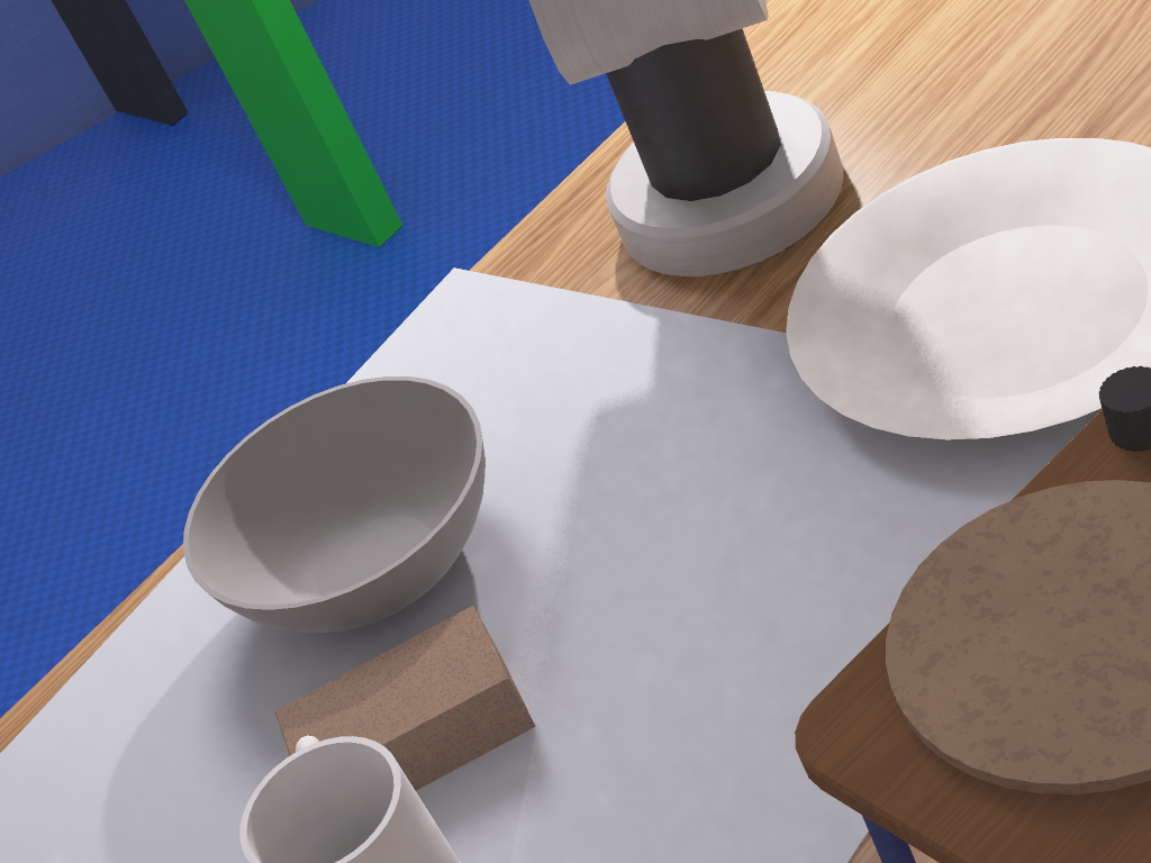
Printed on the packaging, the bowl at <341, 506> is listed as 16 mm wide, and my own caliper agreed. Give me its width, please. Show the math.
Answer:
16 mm can't be right, so I'll go by the picture.
Depth ≈ 103.4 cm
Edge pixels: (196, 583), (481, 440)
Span in pixels = √((481 − 196)² + (583 − 440)²) = 319 px
Focal length ≈ 2110 px
Physical span = depth × span in pixels / focal length = 103.4 × 319 / 2110 = 15.6 cm
